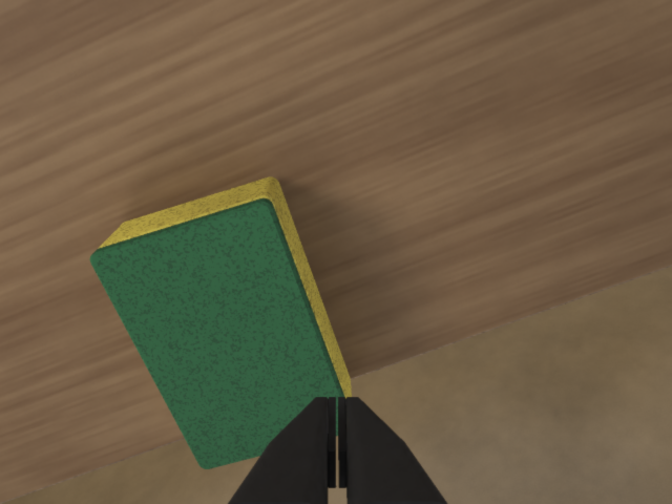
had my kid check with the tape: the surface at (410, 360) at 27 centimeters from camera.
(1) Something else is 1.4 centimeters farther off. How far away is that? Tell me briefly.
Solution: That would be 28.4 centimeters.
